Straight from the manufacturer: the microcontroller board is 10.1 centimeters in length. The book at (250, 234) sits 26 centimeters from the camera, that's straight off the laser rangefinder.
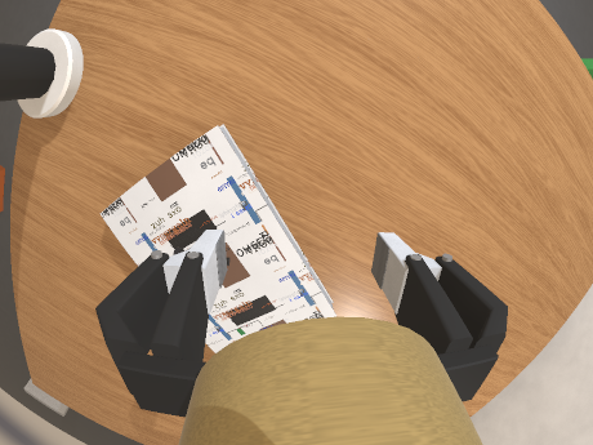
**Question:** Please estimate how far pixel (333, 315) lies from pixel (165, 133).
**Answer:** Straight line: 25.4 centimeters.

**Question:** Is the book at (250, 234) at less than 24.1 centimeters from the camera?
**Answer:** no

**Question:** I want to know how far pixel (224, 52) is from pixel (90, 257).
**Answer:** Straight line: 28.1 centimeters.

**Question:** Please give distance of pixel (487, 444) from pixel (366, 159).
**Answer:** Straight line: 66.9 centimeters.

